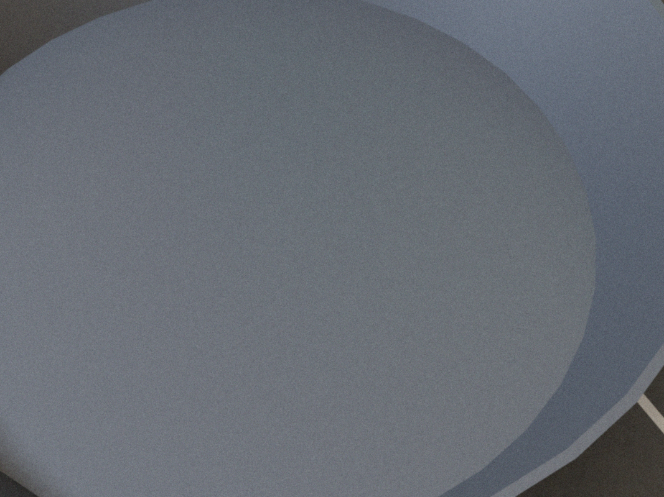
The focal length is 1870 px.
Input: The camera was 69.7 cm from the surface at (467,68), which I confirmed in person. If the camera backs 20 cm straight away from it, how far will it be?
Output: 89.7 cm.
